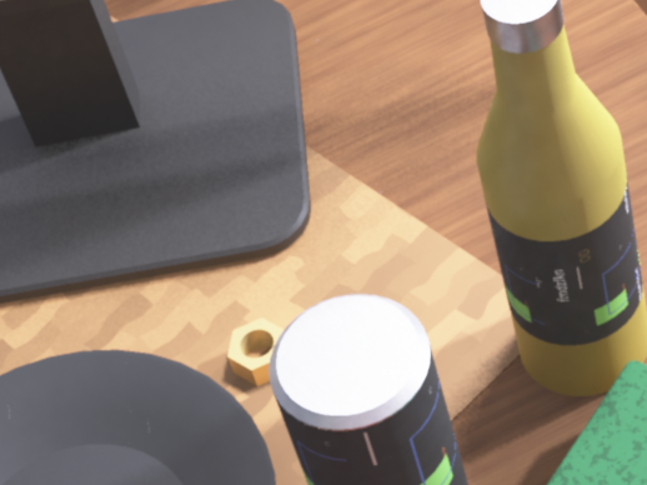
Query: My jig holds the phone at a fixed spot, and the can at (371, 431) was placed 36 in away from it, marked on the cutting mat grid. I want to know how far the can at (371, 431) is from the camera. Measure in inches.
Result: 36 in
